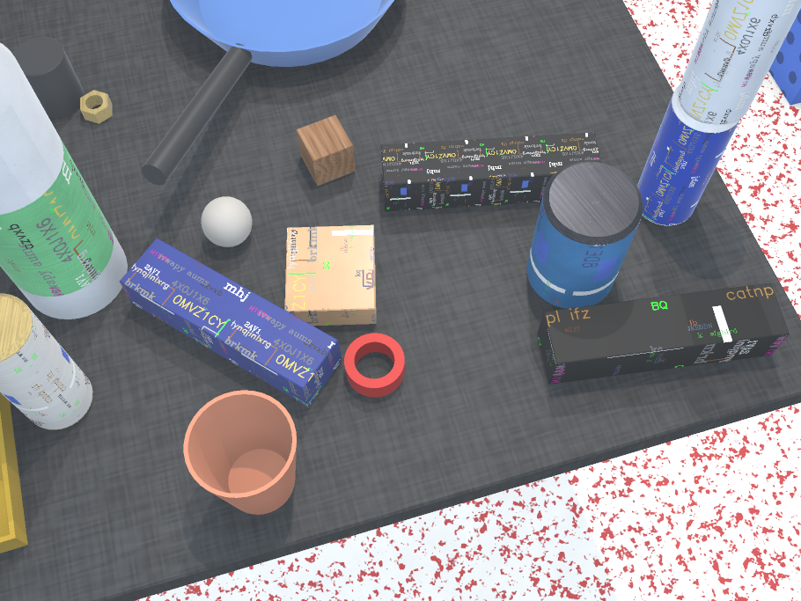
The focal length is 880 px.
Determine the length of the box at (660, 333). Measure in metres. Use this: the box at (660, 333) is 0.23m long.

0.23m

